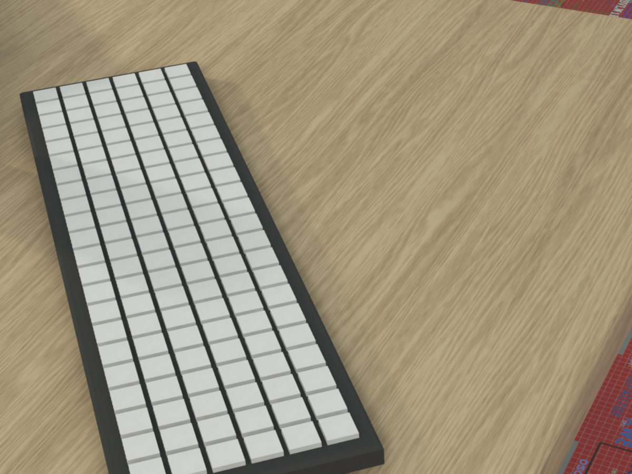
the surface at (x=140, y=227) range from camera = 83.7 cm
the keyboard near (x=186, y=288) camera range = 78.9 cm
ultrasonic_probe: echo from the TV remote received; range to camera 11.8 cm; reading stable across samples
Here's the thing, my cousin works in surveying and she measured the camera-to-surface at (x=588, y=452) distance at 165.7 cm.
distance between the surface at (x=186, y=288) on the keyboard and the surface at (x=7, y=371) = 10.9 cm
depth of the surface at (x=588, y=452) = 165.7 cm
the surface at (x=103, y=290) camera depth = 78.6 cm
